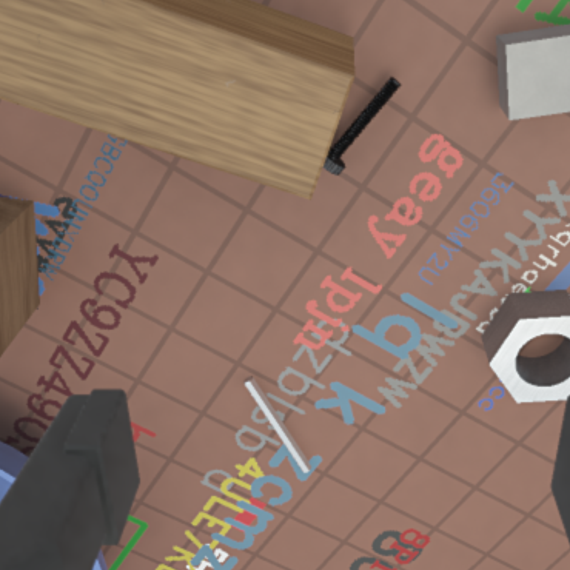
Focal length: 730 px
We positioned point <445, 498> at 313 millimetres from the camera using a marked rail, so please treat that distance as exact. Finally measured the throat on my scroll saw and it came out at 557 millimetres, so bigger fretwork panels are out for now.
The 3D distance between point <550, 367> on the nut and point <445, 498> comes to 82 millimetres.
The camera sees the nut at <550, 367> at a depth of 267 millimetres.
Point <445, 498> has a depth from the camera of 313 millimetres.
